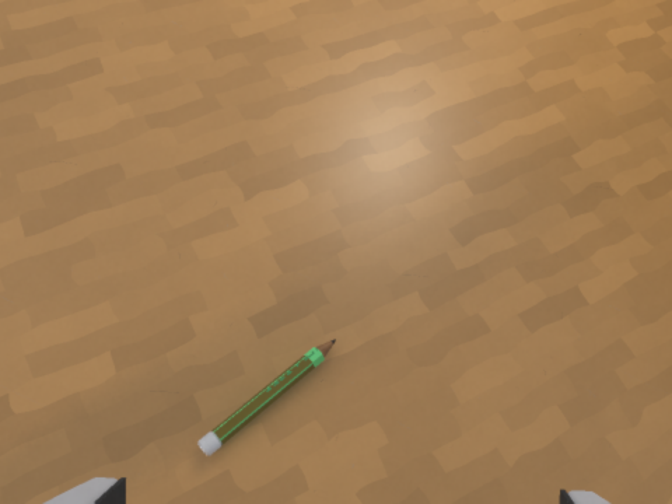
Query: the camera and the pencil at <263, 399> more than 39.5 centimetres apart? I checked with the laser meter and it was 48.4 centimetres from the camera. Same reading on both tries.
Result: yes
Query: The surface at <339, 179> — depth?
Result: 59.6 centimetres
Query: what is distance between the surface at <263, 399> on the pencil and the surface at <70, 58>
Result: 37.1 centimetres
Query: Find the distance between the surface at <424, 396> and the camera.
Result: 51.1 centimetres
